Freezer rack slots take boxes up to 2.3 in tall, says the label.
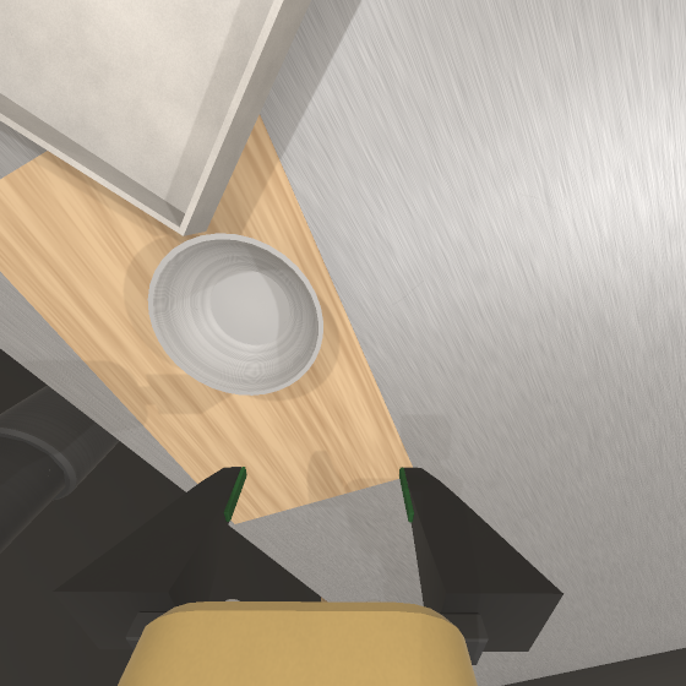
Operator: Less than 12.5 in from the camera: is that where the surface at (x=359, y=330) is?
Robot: Yes.
